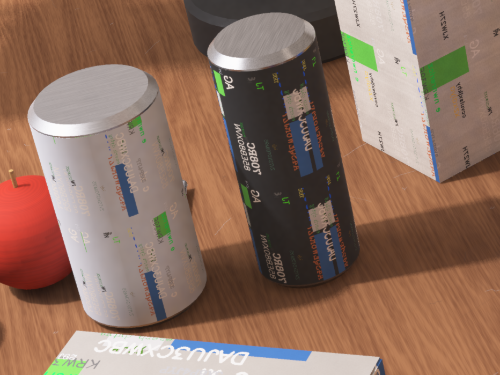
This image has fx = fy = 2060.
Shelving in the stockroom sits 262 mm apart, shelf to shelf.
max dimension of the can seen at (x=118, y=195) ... 134 mm
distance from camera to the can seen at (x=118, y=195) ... 1001 mm
